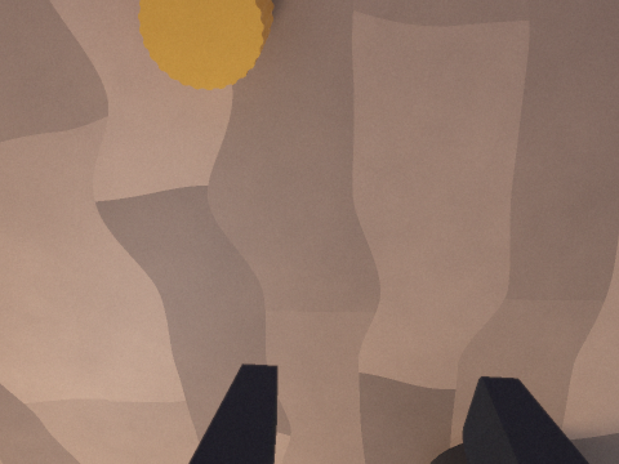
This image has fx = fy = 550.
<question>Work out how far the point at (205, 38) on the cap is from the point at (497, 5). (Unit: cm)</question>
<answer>9.3</answer>
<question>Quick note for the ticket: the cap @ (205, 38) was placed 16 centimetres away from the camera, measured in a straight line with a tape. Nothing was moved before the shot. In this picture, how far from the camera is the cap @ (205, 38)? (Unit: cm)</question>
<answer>16</answer>
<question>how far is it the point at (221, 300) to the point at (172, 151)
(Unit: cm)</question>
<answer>7.9</answer>
